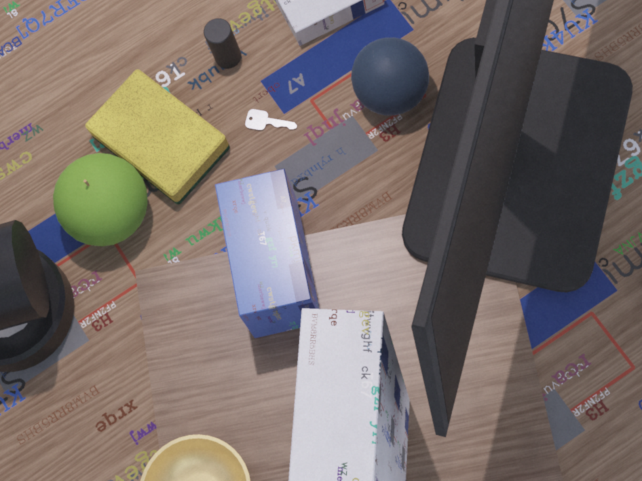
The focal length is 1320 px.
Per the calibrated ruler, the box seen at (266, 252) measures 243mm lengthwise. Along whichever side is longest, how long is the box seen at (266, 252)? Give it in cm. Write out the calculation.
Real span ≈ 24.3 cm (given)
So the length is 24.3 cm.
